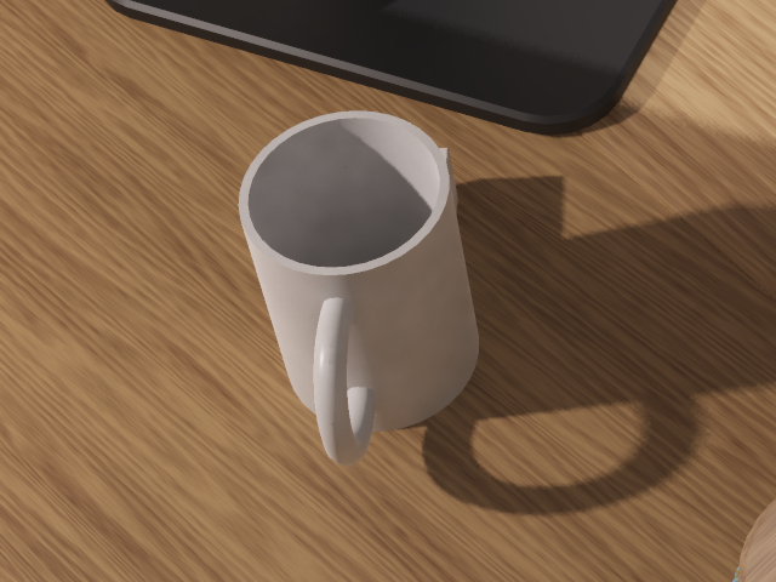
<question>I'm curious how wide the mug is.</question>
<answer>Approximately 0.064 metres.</answer>
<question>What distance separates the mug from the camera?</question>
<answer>That's 0.678 metres.</answer>
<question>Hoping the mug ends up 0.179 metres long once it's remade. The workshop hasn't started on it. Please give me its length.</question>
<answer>Around 0.106 metres long.</answer>
